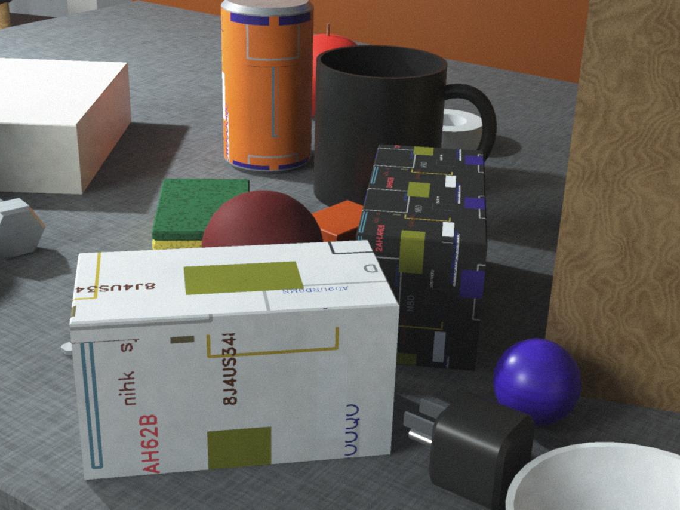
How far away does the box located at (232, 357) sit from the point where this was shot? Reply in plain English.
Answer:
The depth of the box located at (232, 357) is 412 mm.
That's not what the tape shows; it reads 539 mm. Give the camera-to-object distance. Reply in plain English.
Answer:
The depth of the box located at (232, 357) is 539 mm.
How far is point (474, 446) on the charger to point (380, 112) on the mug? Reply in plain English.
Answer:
In the real scene, point (474, 446) on the charger and point (380, 112) on the mug are separated by 399 mm, point to point.
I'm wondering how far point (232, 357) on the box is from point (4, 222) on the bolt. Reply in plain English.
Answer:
The segment joining point (4, 222) on the bolt and point (232, 357) on the box has a length of 327 mm.
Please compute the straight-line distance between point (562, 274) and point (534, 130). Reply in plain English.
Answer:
The distance from point (562, 274) to point (534, 130) is 546 mm.
